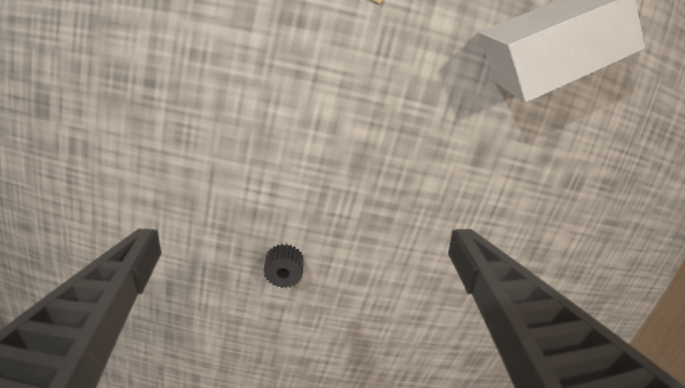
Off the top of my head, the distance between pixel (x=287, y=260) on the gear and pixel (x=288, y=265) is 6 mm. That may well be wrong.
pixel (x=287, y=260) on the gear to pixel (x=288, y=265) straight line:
4 mm
